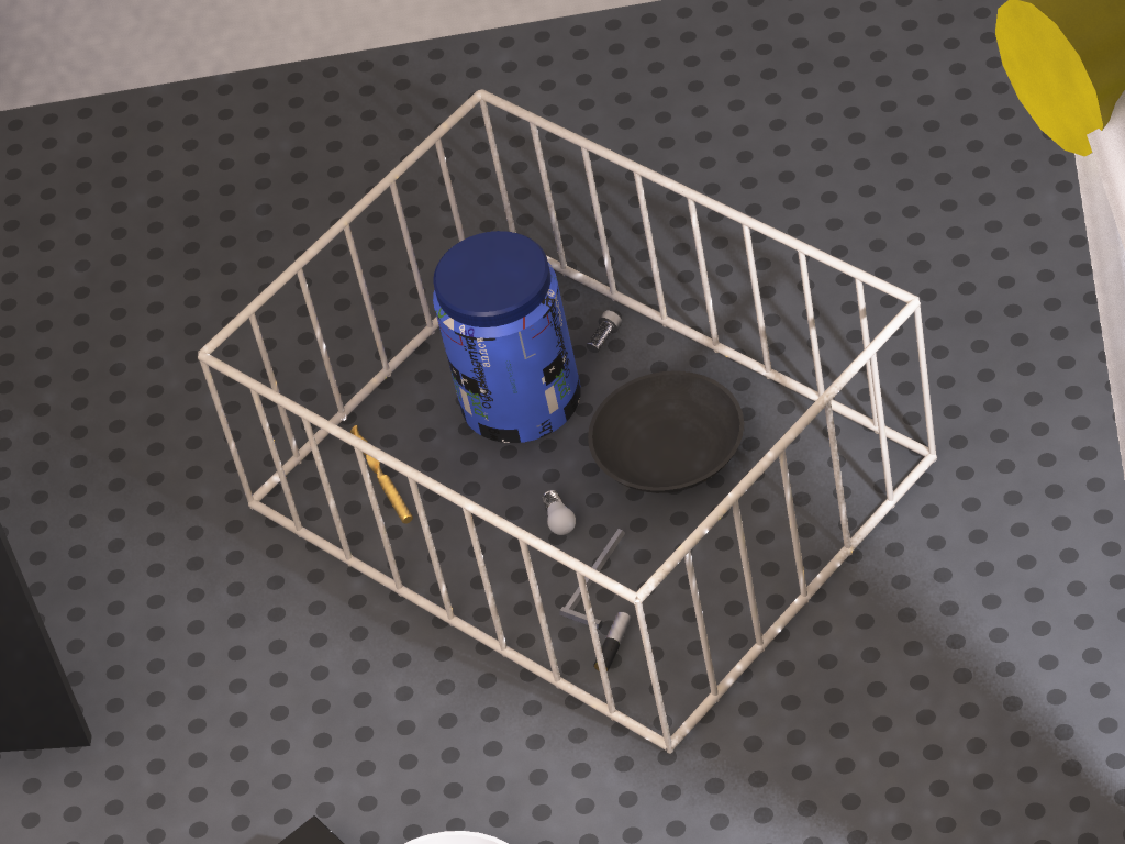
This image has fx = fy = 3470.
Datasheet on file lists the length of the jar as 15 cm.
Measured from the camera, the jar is 231 cm away.
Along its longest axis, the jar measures 15 cm.
